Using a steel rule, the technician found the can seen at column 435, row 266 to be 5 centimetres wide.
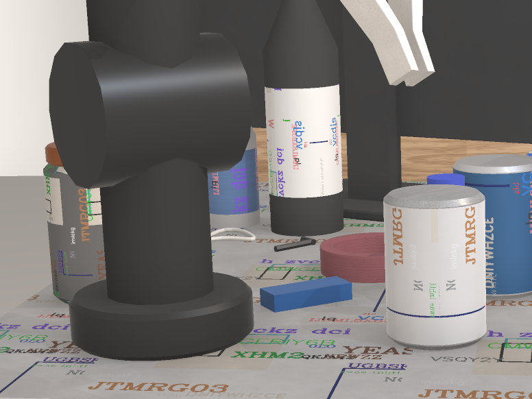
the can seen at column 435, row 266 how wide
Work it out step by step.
Actual size ≈ 5.0 cm (given)
There's nothing to calculate: the width is 5.0 cm.
